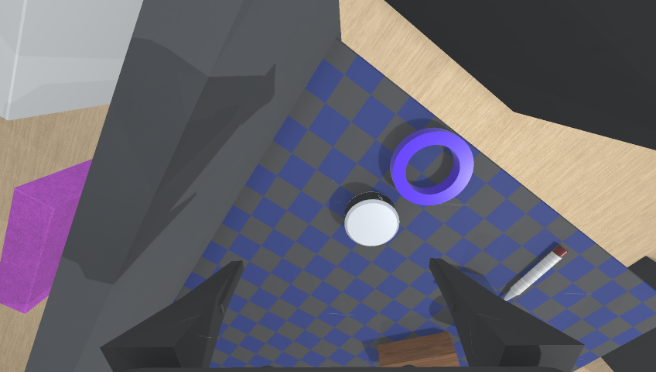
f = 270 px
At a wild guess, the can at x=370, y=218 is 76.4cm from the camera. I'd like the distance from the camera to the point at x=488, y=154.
134.7cm
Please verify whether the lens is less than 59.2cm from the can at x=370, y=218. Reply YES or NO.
YES
